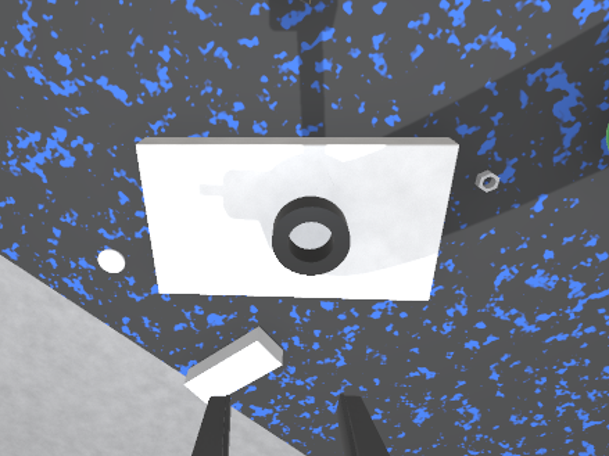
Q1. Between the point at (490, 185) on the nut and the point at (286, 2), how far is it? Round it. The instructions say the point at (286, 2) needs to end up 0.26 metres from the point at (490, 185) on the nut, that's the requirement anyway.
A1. 0.19 metres

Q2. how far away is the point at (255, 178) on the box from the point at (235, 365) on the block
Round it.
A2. 0.18 metres

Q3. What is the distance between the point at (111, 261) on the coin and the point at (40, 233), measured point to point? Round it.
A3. 0.06 metres

